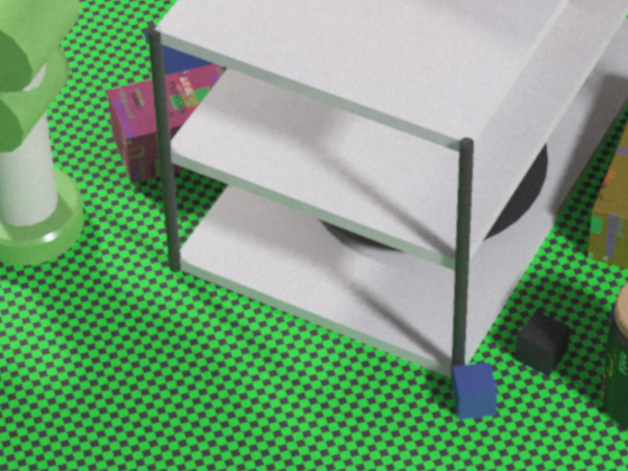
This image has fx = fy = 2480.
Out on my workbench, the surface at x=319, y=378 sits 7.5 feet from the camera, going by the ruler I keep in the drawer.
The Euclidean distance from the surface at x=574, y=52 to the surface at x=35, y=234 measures 1.8 feet.
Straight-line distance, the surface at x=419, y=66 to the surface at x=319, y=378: 1.1 feet.
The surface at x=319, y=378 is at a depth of 7.5 feet.
